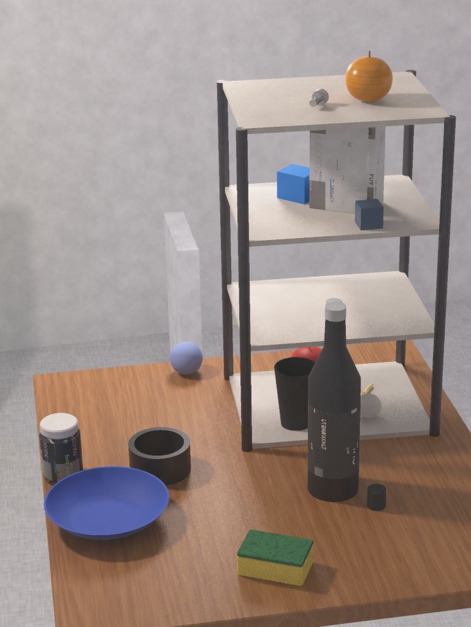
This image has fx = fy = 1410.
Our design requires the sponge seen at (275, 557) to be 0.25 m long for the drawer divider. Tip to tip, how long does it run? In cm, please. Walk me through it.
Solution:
Depth ≈ 190.2 cm
Opposite edges: (238, 551), (312, 563)
Size in the image = √((312 − 238)² + (563 − 551)²) = 75 px
Actual size = depth × size in the image / focal length = 190.2 × 75 / 1410 = 10.1 cm
